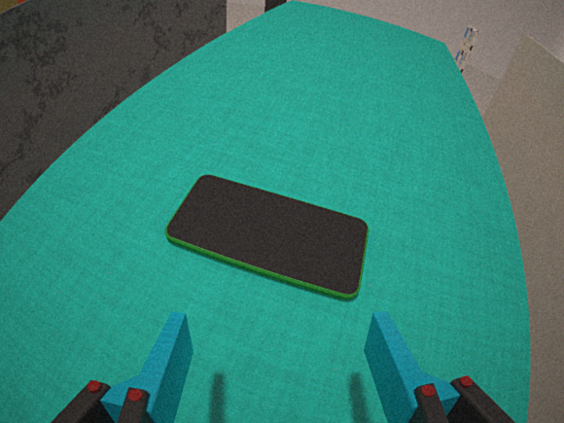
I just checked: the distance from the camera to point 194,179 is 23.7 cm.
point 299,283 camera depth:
18.3 cm
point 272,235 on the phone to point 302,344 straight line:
7.6 cm
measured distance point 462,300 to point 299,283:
12.9 cm
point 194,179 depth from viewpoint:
23.7 cm
